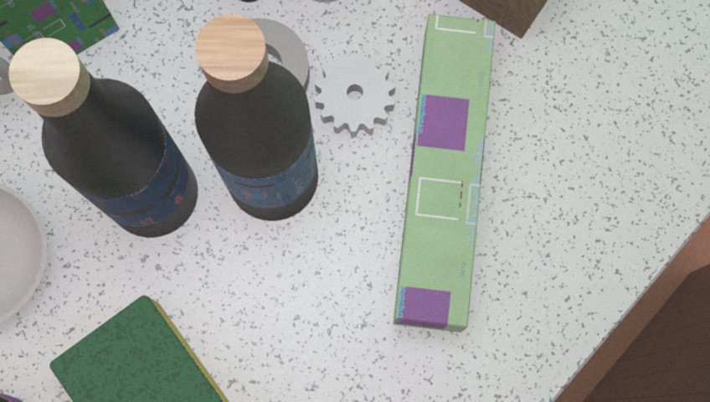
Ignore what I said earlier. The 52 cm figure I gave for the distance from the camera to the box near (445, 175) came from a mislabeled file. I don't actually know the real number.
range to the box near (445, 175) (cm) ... 60.6
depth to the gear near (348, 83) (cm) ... 64.4
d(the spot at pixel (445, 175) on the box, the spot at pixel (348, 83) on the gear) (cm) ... 9.4
